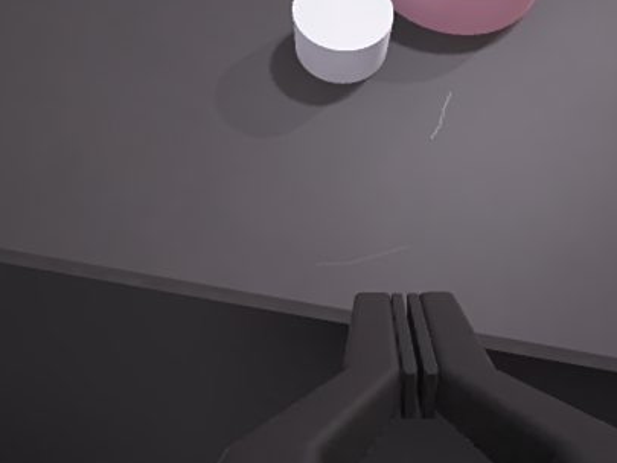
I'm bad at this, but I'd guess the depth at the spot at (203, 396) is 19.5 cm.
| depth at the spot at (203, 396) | 95.7 cm. |
